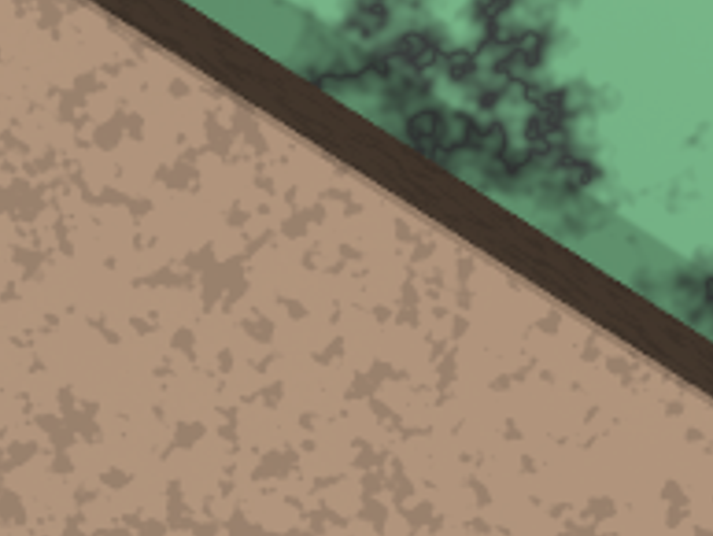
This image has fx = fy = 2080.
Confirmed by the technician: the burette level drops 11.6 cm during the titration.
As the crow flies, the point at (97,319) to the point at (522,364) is 4.9 cm.
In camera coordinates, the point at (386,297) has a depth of 23.7 cm.
